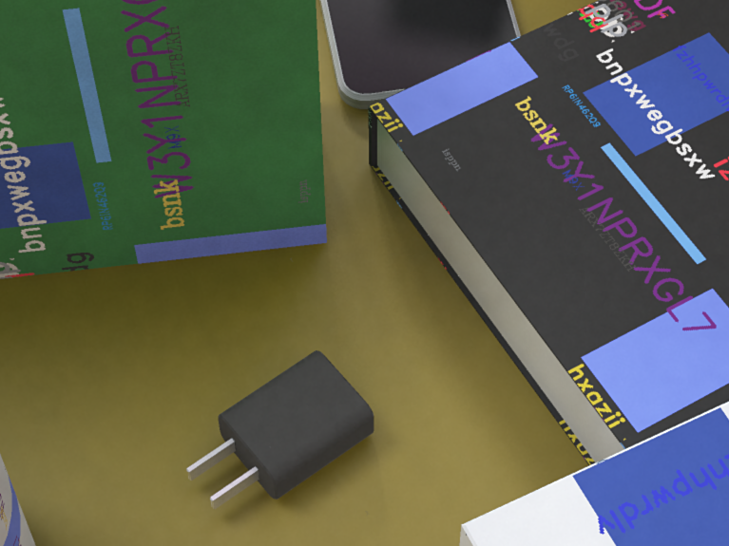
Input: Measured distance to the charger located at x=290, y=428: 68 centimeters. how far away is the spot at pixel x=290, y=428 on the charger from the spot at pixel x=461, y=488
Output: 7.1 centimeters
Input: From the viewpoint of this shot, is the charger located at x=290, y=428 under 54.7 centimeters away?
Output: no
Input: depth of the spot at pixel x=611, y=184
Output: 71.7 centimeters
